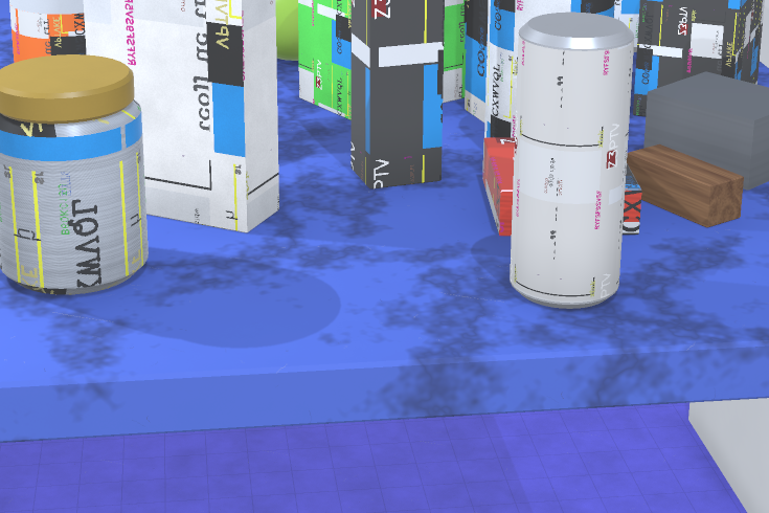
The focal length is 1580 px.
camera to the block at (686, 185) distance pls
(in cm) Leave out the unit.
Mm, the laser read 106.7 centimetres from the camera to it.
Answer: 106.7
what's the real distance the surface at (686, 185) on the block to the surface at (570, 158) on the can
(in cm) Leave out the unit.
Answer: 19.2
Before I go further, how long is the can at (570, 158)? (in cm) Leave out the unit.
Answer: 17.4
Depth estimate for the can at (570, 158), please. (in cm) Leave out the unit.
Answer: 90.5
